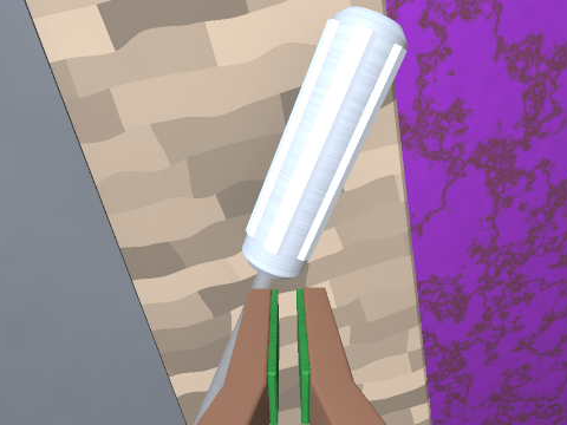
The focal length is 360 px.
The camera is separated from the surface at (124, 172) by 11.4 centimetres.
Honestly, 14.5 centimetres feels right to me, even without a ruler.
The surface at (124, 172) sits 11.4 centimetres from the camera.
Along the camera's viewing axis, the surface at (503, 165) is 118.4 centimetres out.
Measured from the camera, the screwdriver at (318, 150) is 9.6 centimetres away.
